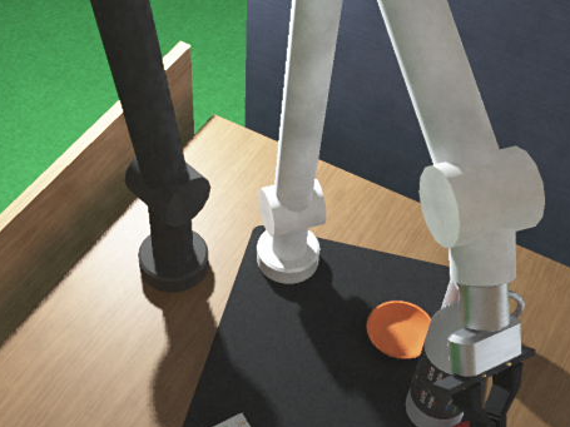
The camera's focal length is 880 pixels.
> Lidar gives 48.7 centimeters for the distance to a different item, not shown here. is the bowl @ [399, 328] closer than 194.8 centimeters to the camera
Yep.
